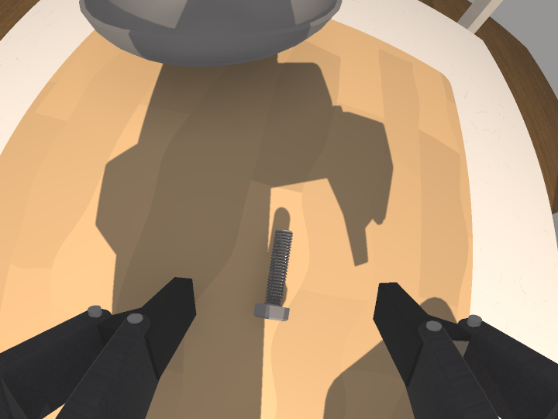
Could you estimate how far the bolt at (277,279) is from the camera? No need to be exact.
About 11 cm.
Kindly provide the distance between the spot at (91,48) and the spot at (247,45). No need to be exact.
About 13 cm.
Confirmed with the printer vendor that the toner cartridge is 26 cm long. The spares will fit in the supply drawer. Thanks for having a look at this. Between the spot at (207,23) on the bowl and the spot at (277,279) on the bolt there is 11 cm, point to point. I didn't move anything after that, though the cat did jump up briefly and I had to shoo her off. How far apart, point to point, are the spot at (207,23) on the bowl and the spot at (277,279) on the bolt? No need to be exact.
11 cm.
